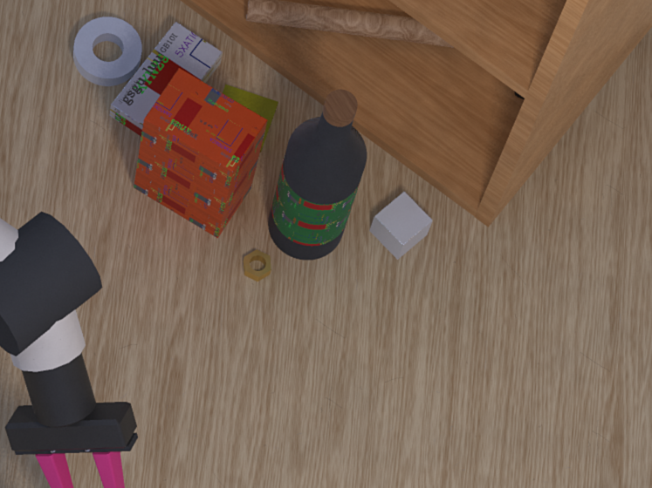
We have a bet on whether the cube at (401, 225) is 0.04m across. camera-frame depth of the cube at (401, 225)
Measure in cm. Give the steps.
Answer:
True size ≈ 5.2 cm
Edges: (382, 244), (419, 207)
Size in the image = √((419 − 382)² + (244 − 207)²) = 52 px
Focal length ≈ 3140 px
Distance = focal length × true size / size in the image = 3140 × 5.2 / 52 = 314.0 cm
